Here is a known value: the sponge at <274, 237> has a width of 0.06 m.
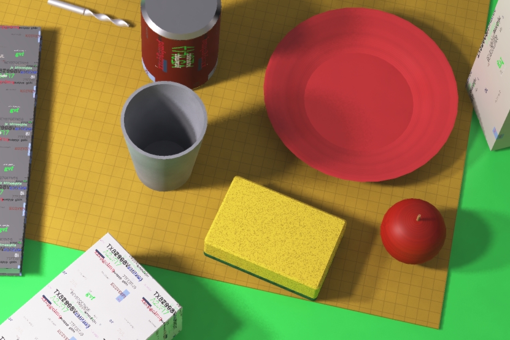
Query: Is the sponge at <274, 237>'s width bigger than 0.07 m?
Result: no
